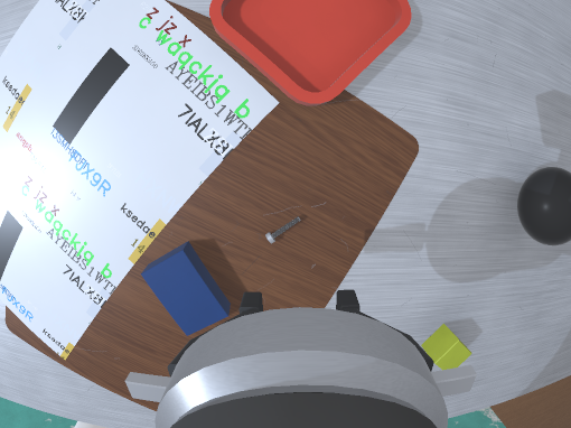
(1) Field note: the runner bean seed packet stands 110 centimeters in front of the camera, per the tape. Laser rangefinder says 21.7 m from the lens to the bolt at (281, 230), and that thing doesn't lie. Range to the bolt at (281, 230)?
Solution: It looks closer to 21.7 centimeters, so I'd double-check that 21.7 m.
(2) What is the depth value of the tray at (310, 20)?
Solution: 18.7 centimeters
